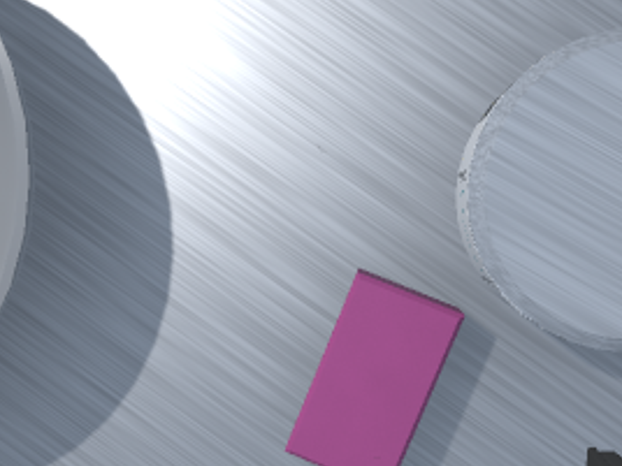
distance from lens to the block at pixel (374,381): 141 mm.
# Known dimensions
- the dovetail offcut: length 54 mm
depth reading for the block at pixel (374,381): 141 mm
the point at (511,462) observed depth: 153 mm
